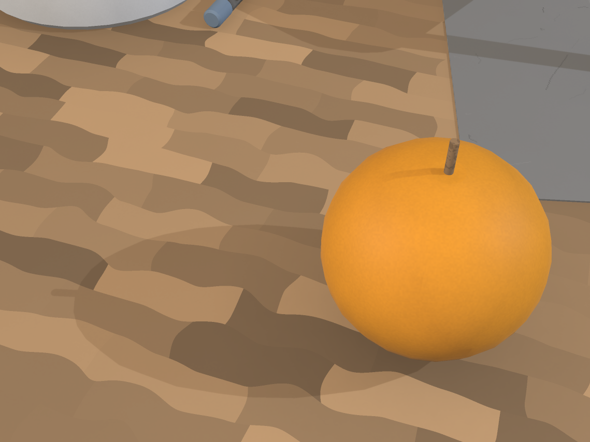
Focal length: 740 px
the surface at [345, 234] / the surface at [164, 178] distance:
0.1 metres
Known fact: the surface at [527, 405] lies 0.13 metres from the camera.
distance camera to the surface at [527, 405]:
0.13 metres
